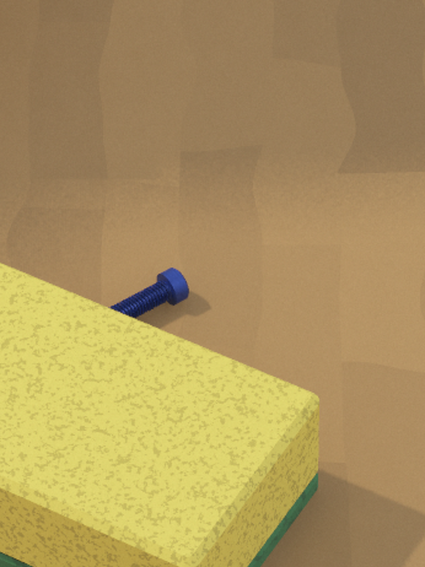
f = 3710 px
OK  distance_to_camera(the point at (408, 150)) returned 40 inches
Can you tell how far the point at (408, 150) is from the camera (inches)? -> 40 inches
